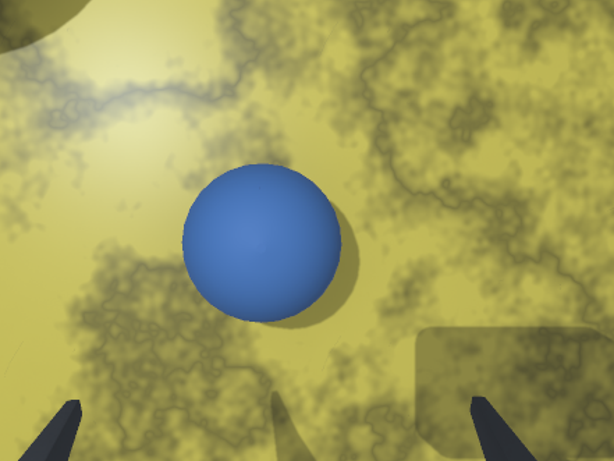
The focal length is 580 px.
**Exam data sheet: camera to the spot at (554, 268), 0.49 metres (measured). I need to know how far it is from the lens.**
0.49 metres

